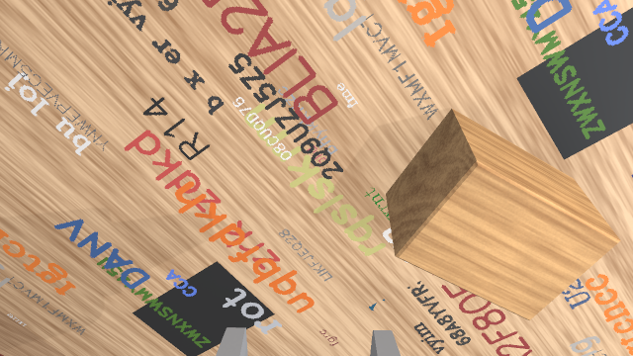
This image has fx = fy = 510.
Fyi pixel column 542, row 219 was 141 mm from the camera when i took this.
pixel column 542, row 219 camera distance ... 141 mm.
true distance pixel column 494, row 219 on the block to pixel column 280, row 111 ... 73 mm.
